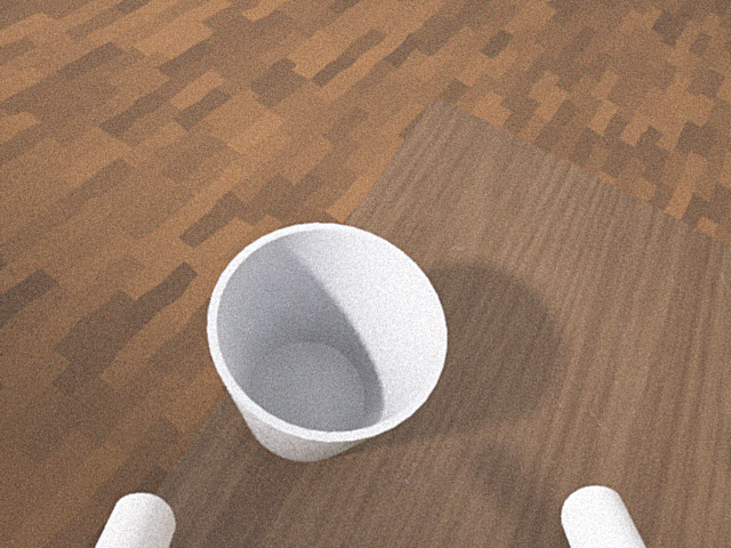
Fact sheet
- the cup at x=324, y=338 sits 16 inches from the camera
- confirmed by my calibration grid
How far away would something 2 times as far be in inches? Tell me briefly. That comes to 32 inches.
